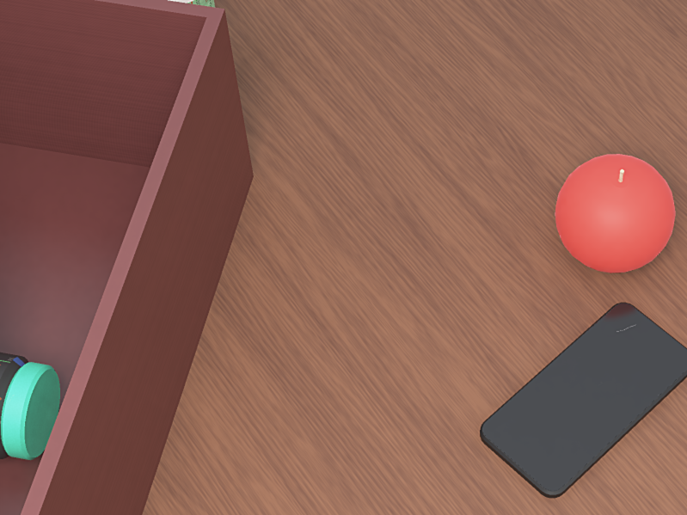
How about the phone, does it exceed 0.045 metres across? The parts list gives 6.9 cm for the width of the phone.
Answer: Yes
